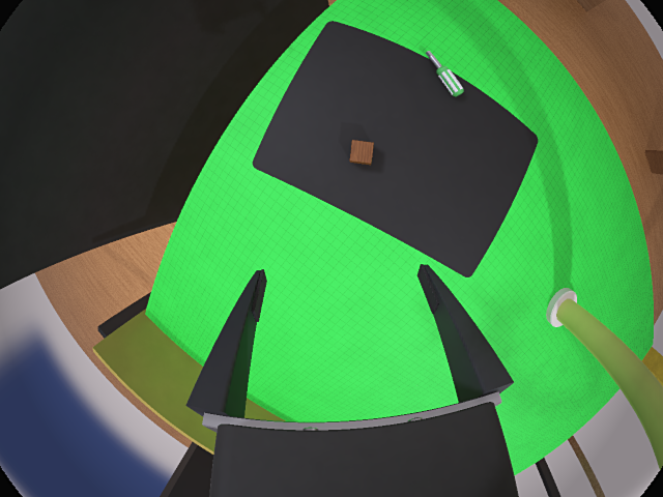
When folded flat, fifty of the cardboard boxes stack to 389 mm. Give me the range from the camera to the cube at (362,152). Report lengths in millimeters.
325 mm.

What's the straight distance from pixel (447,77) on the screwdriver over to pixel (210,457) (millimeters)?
2186 mm.

